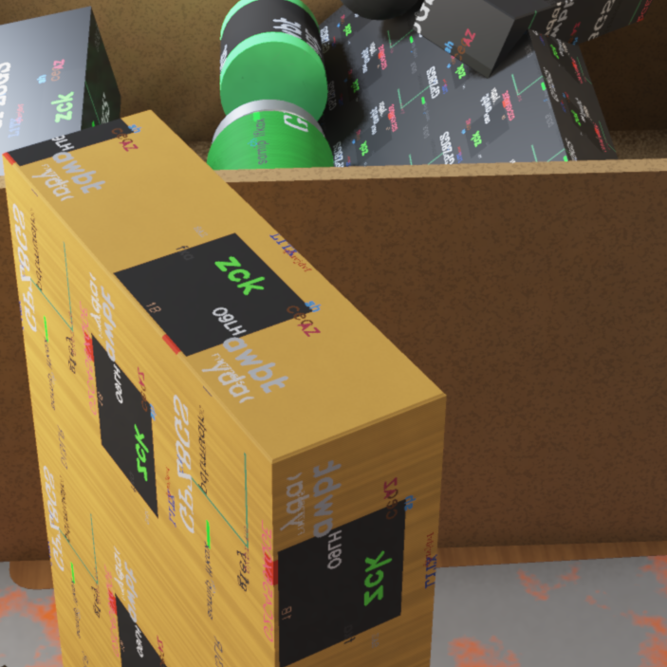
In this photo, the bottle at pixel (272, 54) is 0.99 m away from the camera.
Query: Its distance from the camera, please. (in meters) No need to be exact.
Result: 0.99 m.
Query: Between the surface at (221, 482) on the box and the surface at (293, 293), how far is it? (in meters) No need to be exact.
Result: 0.06 m.
